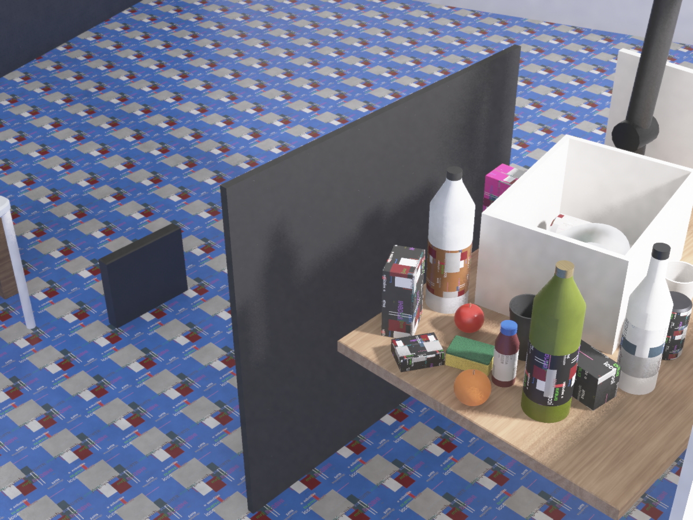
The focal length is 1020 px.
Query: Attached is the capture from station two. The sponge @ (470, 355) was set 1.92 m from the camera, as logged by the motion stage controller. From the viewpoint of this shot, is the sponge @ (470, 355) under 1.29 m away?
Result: No.
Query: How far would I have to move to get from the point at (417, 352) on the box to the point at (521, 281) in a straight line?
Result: 0.26 m.
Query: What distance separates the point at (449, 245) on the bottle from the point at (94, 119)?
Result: 2.84 m.
